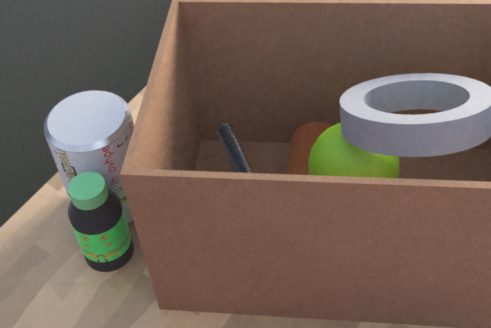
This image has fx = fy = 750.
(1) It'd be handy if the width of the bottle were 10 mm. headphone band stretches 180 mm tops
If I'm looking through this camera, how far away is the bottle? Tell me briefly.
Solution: Close to 610 mm.
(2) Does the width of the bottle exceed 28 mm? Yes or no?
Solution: Yes.
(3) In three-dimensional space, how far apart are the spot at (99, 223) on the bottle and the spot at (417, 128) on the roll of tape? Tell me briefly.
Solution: It comes to 269 mm.
